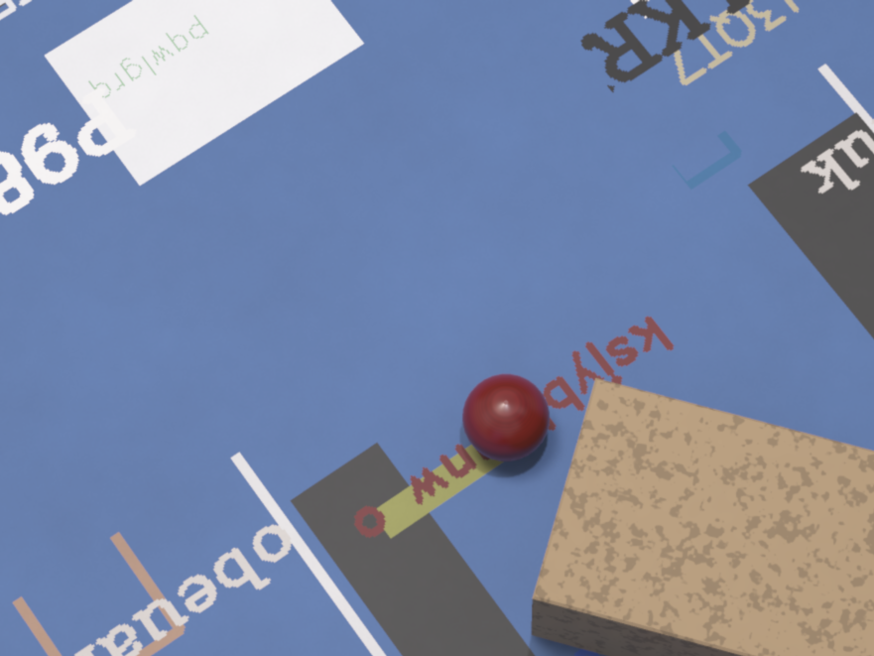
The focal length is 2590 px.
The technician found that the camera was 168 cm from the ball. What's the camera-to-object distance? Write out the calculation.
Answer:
Depth = 168.0 cm, as given
So the depth is 168.0 cm.
